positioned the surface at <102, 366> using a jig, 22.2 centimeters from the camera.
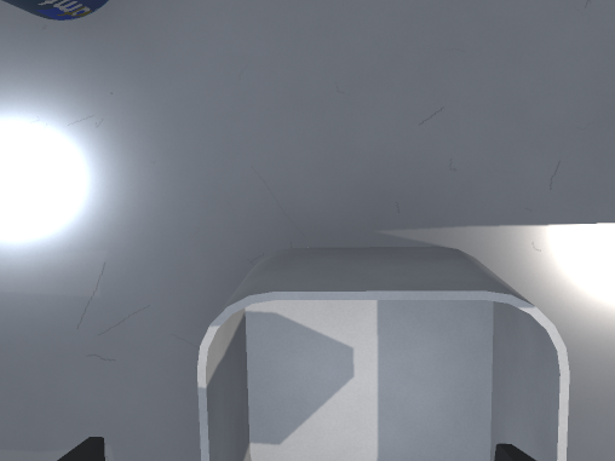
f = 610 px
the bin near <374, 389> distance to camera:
21.5 centimeters
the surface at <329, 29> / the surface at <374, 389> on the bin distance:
12.3 centimeters
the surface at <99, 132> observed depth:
21.1 centimeters
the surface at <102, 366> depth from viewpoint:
22.2 centimeters
